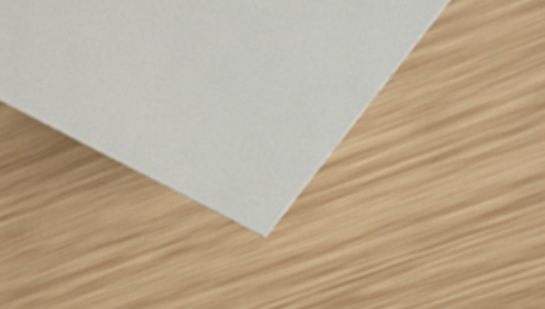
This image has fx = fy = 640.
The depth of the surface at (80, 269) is 21.6 cm.
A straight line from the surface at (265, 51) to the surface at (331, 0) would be 1.6 cm long.
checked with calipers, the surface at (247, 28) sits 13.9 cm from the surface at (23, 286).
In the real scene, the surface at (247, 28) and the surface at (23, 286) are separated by 13.9 cm, point to point.
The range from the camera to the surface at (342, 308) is 23.1 cm.
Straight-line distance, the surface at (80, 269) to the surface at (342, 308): 9.4 cm.
